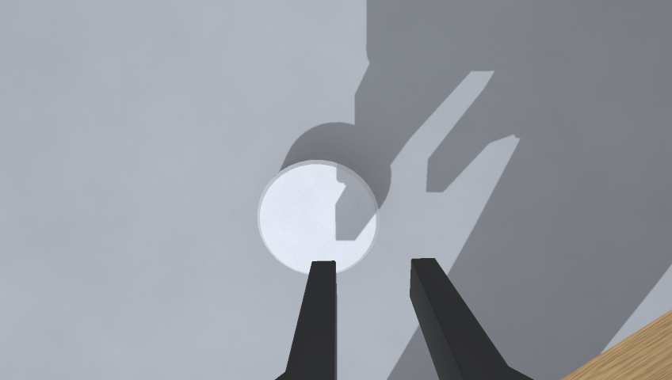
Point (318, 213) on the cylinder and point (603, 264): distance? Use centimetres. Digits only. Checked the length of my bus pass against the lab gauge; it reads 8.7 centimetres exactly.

13.8

